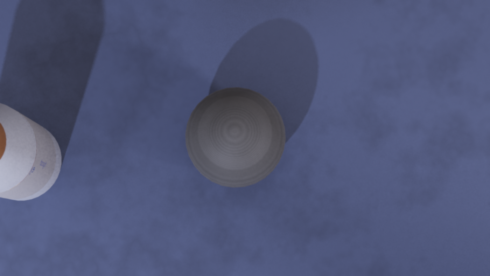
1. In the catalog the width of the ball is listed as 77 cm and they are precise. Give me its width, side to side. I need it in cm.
77 cm can't be right. It looks like about 5.3 cm.
